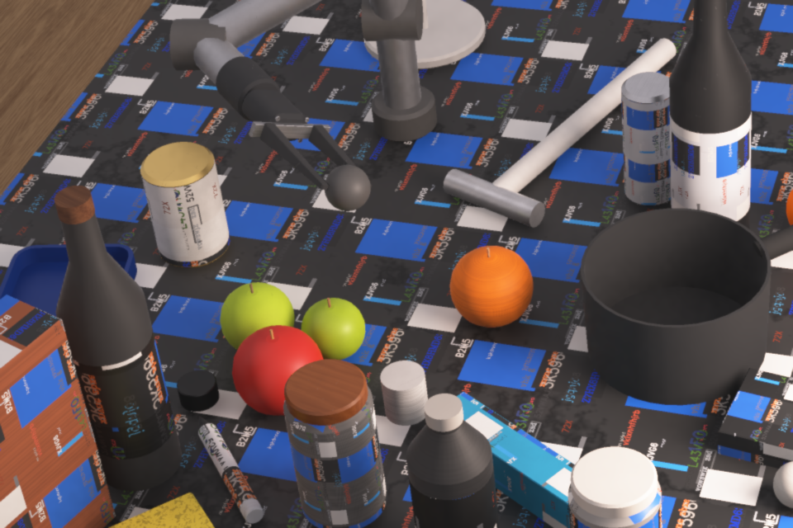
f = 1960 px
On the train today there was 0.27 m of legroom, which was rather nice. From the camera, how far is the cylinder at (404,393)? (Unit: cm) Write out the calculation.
Real size: about 5.9 cm
Edge pixels: (400, 360), (408, 425)
Size in the image = sqrt((408 - 400)^2 + (425 - 360)^2) = 65 px
Distance = focal length * real size / size in the image = 1960 * 5.9 / 65 = 177.9 cm
